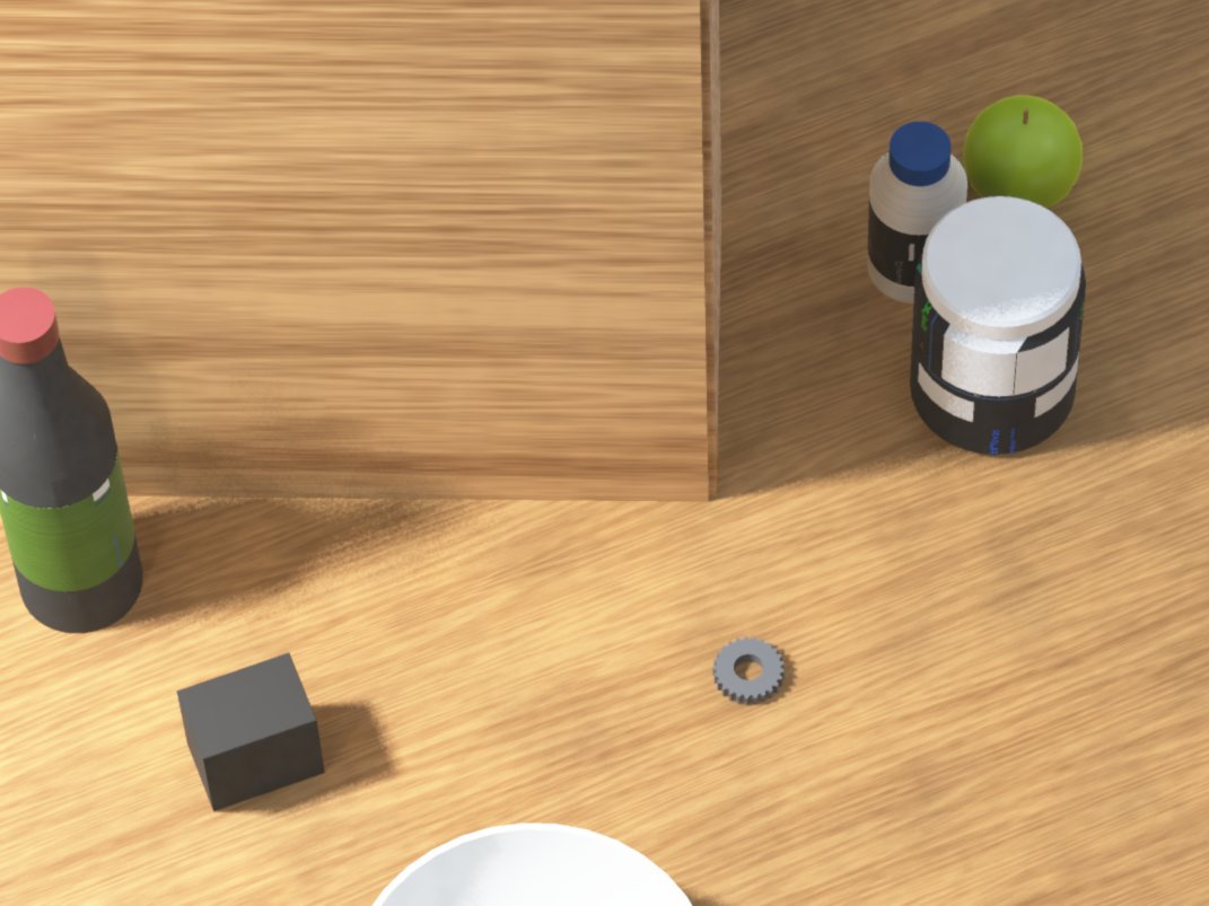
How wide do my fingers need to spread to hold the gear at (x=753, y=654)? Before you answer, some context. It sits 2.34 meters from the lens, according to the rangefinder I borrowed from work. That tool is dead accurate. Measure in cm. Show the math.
Distance = 234.0 cm (from the question)
Edges: (713, 670), (783, 670)
Span in the image = 783 - 713 = 70 px
Focal length: about 4920 px
Real span = distance * span in the image / focal length = 234.0 * 70 / 4920 = 3.3 cm
